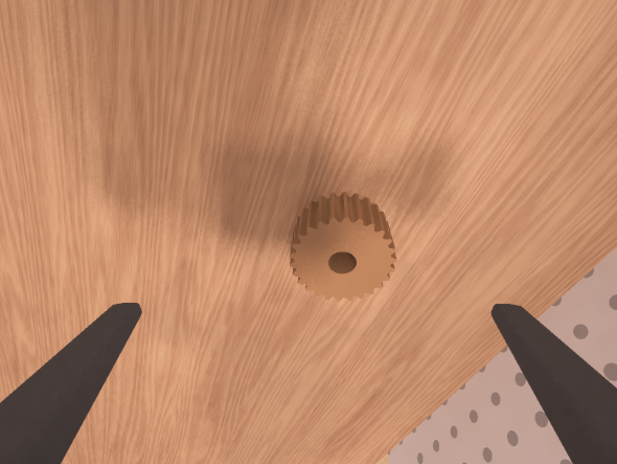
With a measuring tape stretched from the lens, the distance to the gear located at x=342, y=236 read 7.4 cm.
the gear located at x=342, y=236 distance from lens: 7.4 cm
